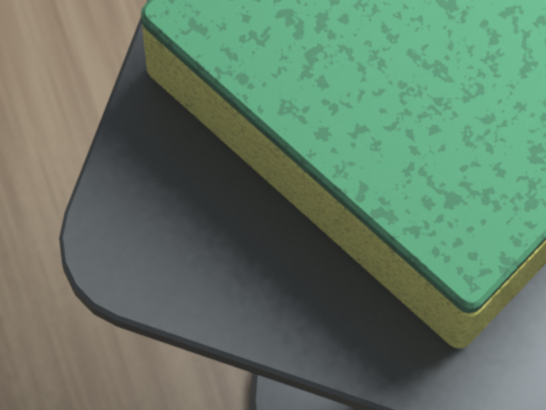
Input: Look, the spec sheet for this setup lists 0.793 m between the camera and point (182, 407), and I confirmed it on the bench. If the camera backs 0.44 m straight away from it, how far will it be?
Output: 1.233 m
